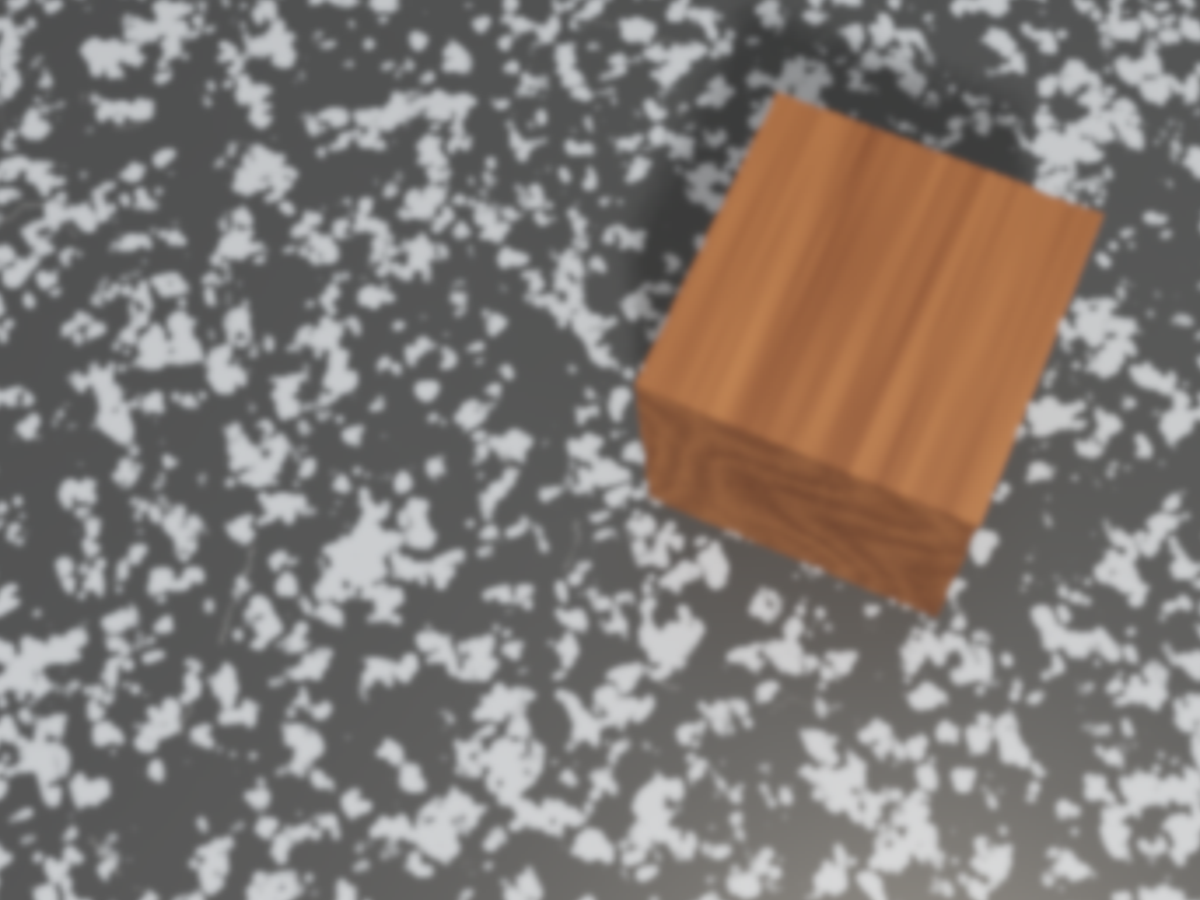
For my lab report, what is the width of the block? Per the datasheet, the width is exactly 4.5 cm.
4.5 cm
